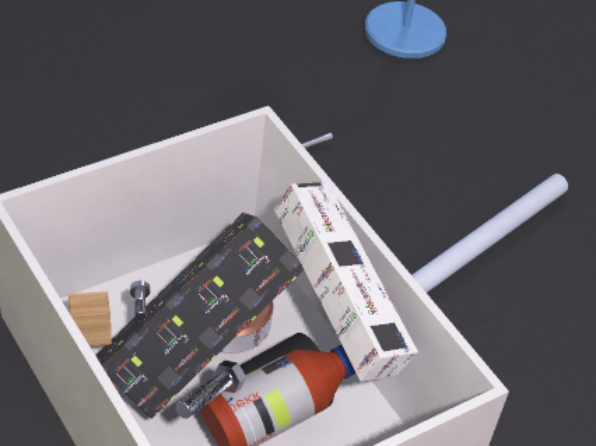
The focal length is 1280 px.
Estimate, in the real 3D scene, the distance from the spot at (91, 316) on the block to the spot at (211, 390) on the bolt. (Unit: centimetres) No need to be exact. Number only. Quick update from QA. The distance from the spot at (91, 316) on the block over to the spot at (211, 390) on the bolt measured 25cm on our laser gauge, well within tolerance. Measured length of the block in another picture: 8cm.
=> 25
